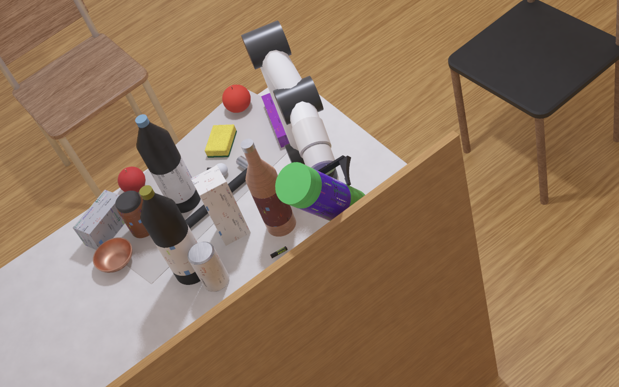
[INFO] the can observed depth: 2.04 metres
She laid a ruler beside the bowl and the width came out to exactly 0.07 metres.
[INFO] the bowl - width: 0.07 metres
